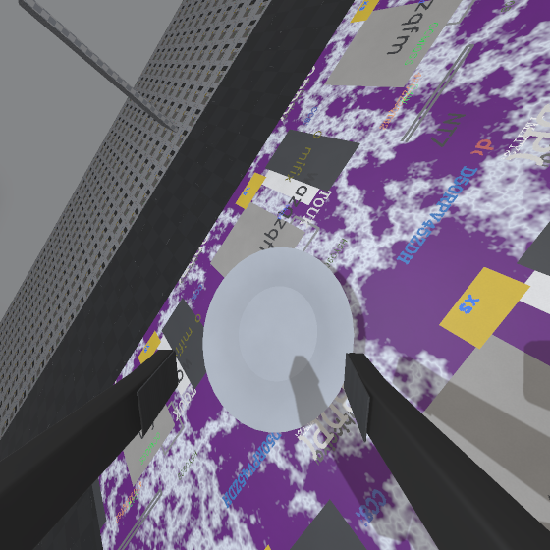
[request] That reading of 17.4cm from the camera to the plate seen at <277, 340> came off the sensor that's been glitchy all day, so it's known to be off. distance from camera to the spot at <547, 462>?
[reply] Approx. 11.1cm.
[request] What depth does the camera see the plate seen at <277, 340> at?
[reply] Approx. 20.1cm.
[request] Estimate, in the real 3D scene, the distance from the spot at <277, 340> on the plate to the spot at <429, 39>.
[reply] Approx. 29.3cm.
